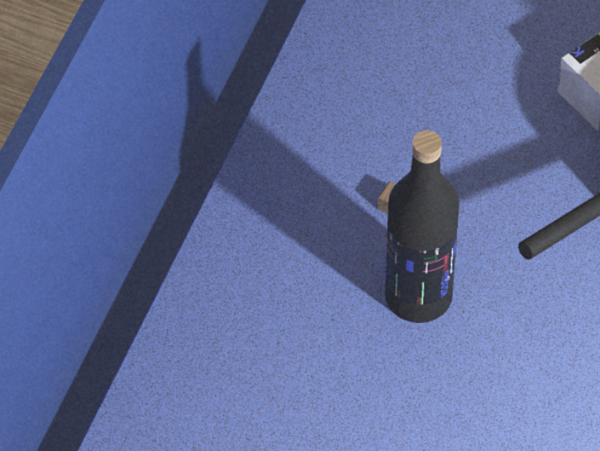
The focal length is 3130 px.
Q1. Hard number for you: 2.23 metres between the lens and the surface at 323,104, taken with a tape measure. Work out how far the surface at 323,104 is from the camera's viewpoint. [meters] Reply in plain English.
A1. The depth is 2.23 metres.

